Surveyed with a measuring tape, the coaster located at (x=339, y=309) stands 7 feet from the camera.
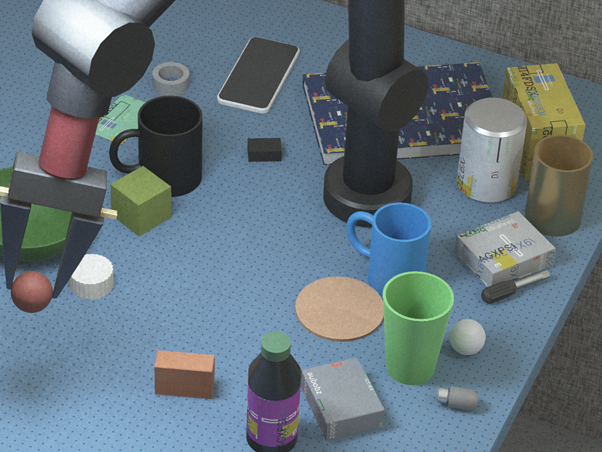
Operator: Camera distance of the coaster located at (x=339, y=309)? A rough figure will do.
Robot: Depth: 7 feet.
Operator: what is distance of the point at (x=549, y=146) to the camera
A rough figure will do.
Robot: It's 7 feet away.
